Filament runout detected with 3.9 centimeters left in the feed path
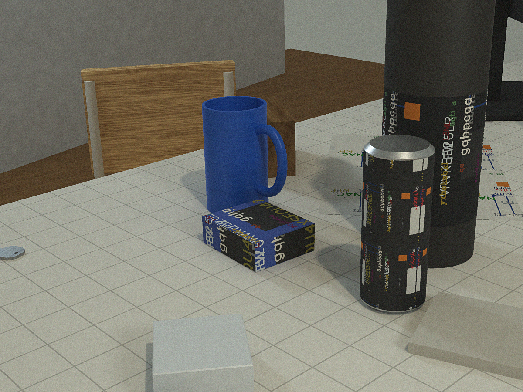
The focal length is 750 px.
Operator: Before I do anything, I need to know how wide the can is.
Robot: I'd put it at 5.1 centimeters.
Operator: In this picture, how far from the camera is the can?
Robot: That's 56.1 centimeters.
